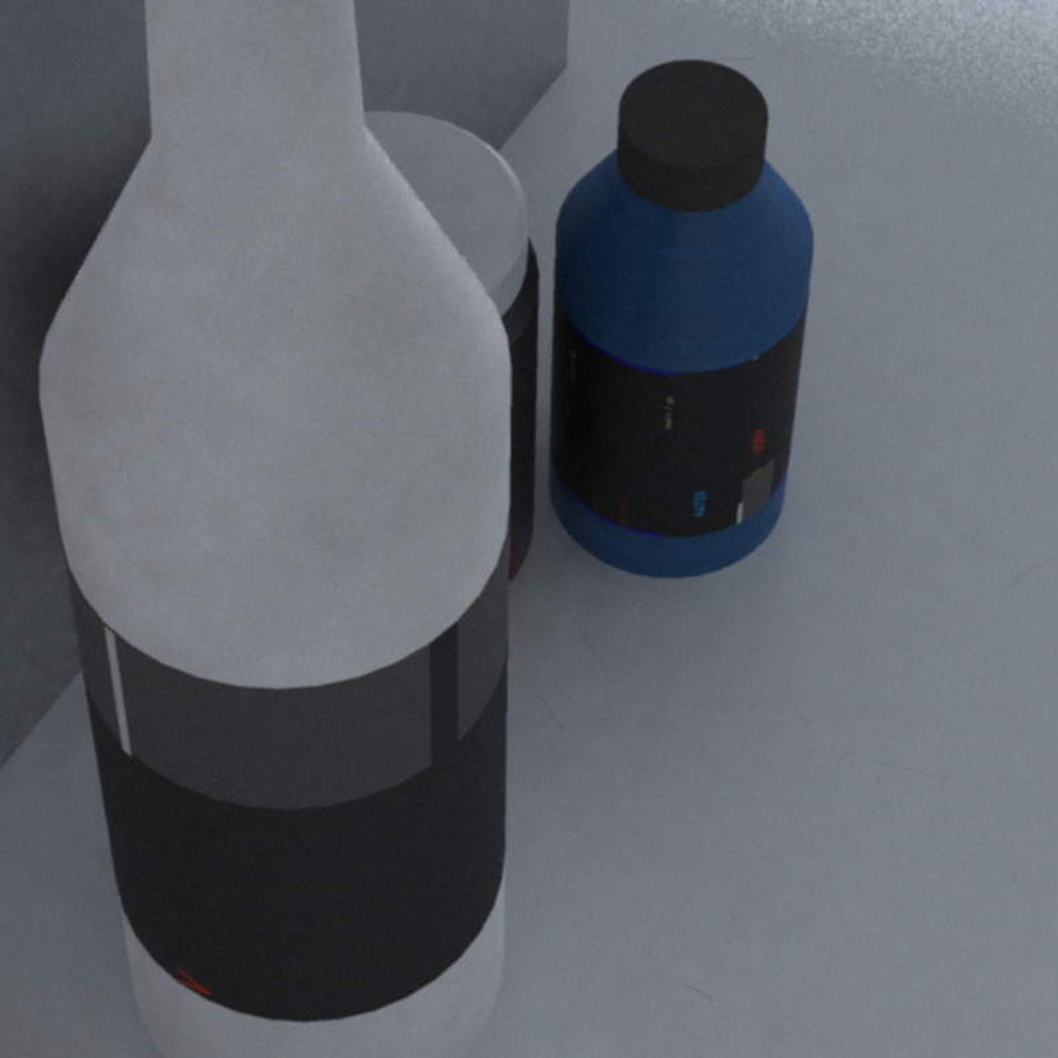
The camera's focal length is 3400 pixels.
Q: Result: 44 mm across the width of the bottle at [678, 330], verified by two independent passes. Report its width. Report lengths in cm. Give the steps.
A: Real size ~ 4.4 cm (as stated)
Answer: 4.4 cm
